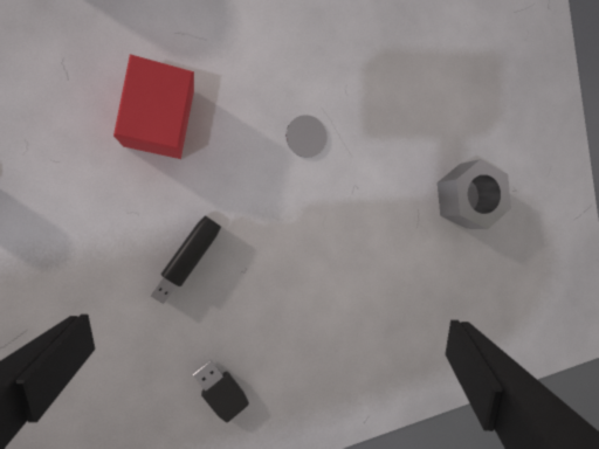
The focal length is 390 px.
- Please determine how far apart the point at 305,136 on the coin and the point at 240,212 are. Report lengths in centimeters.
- 6 cm
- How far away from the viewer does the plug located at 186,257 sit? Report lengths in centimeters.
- 20.5 cm
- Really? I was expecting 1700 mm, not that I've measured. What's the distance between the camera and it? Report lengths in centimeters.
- 20.5 cm
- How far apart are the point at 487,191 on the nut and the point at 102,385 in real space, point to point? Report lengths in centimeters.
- 25.9 cm
